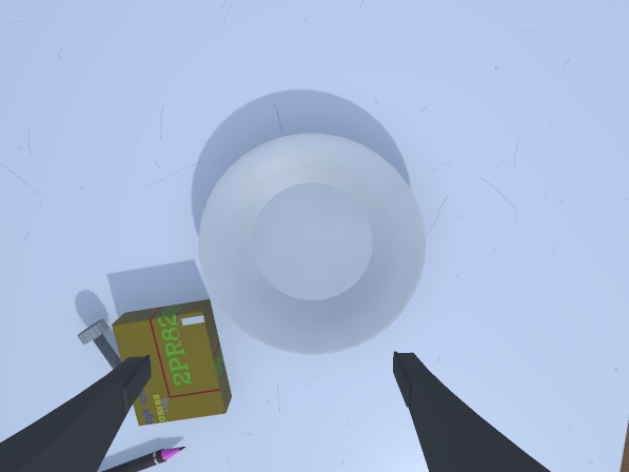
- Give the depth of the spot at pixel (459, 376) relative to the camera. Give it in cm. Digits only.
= 35.8
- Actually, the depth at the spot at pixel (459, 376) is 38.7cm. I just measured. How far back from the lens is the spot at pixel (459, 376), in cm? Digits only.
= 38.7
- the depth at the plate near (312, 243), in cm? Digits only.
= 36.4
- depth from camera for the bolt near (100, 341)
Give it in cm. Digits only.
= 37.4
